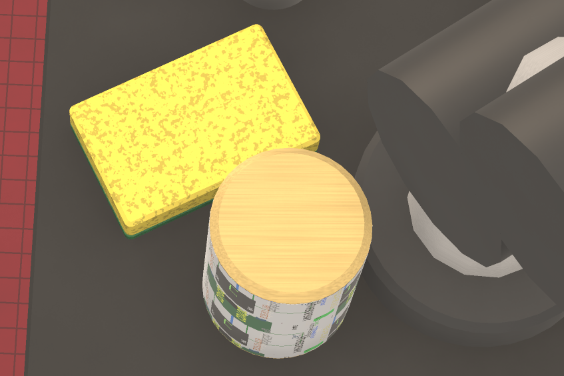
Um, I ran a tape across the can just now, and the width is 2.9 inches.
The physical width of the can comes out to 2.9 inches.
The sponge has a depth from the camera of 44.5 inches.
